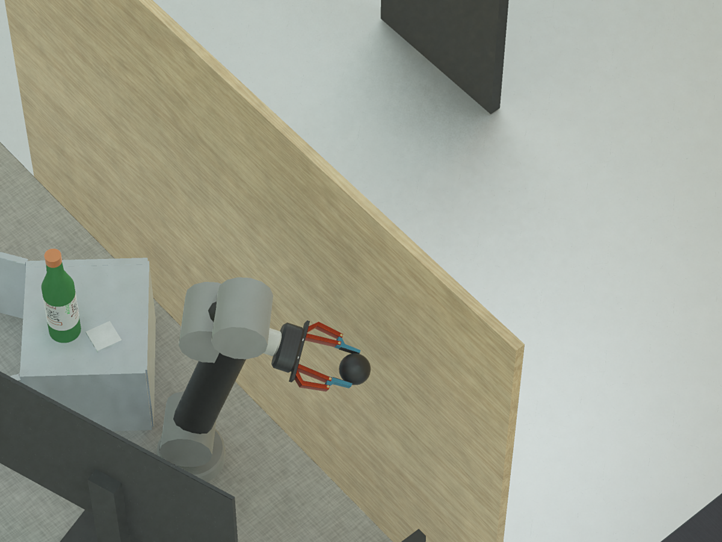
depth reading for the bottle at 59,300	4.28 m
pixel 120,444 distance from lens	4 m
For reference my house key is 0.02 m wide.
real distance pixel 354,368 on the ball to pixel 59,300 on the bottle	0.56 m
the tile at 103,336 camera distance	4.39 m
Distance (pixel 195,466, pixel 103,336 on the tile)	0.29 m
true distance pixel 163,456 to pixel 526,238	1.45 m
